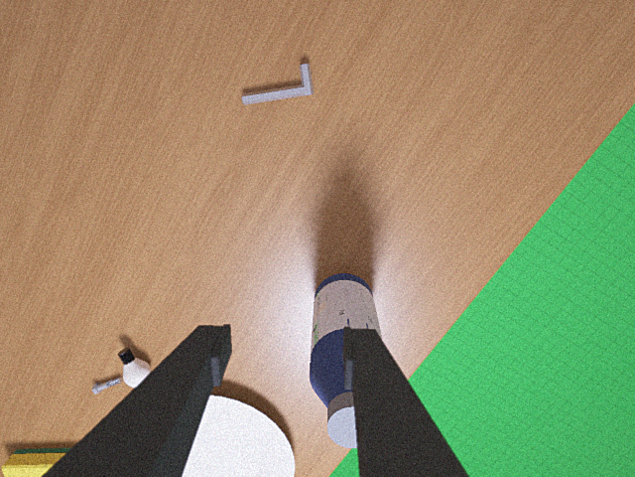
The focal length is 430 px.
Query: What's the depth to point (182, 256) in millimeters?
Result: 389 mm
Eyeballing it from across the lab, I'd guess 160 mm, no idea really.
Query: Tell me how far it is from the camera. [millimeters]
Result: 389 mm
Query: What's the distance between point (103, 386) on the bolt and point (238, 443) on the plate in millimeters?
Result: 149 mm
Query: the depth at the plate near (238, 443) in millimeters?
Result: 454 mm
